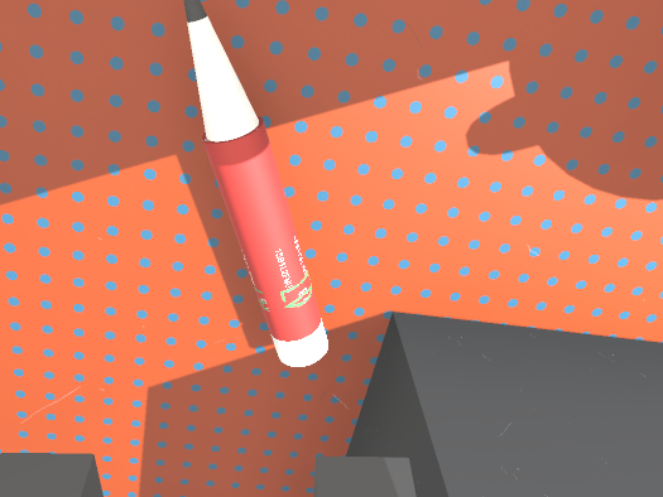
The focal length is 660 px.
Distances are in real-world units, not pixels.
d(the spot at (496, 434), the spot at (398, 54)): 99mm
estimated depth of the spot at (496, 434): 170mm
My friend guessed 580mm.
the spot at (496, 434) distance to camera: 170mm
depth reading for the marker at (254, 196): 165mm
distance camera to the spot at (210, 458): 236mm
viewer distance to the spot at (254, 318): 205mm
